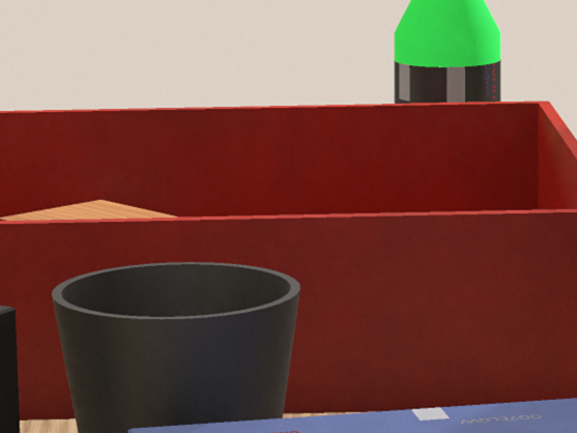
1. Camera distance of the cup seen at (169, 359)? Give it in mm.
That's 803 millimetres.
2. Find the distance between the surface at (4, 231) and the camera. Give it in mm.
Maybe 965 millimetres.
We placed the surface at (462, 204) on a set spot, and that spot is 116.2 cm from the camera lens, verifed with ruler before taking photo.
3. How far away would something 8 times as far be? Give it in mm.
It works out to 9296 millimetres.
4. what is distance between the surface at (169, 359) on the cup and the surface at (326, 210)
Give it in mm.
Straight line: 406 millimetres.
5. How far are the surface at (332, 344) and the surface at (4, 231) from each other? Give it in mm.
It comes to 122 millimetres.
